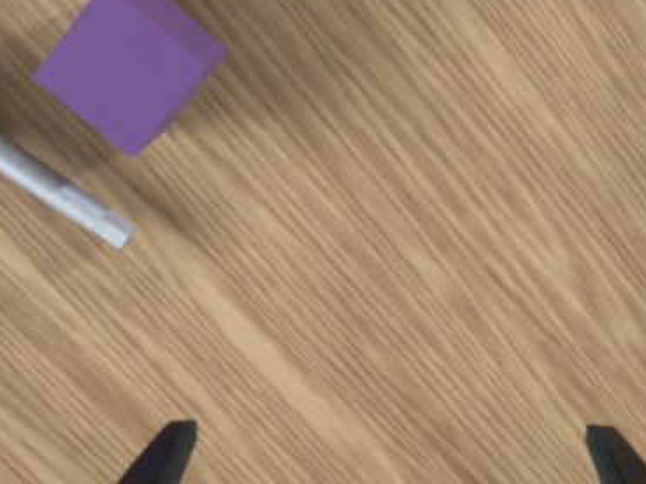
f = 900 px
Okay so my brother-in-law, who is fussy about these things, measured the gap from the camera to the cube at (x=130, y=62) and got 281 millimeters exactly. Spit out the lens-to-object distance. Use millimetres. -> 281
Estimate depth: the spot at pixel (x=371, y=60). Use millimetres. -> 312
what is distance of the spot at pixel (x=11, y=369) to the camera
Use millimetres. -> 366
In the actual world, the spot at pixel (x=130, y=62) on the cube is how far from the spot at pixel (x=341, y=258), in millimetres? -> 106
